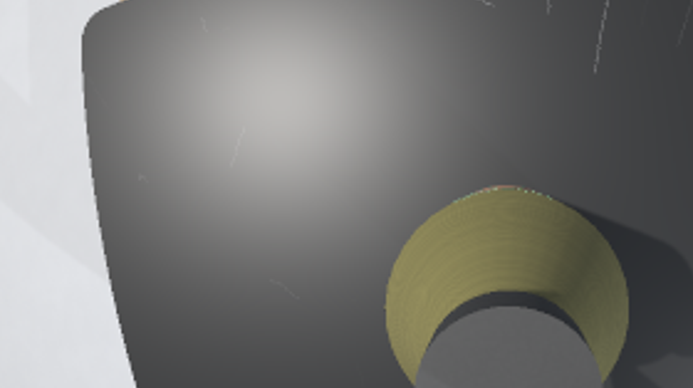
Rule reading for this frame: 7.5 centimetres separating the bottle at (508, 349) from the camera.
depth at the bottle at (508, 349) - 7.5 centimetres
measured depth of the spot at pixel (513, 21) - 23.7 centimetres
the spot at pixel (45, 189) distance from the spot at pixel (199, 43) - 81.8 centimetres
